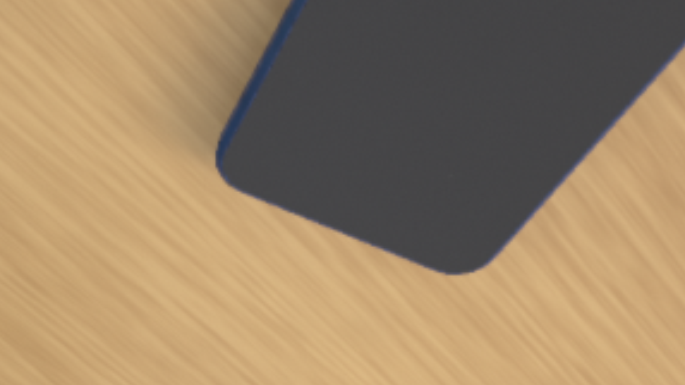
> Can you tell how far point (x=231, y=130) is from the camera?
About 20.9 centimeters.
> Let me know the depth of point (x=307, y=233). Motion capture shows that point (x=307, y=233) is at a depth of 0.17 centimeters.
It looks closer to 23.7 centimeters, so I'd double-check that 0.17 centimeters.
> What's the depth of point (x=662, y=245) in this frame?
About 23.7 centimeters.
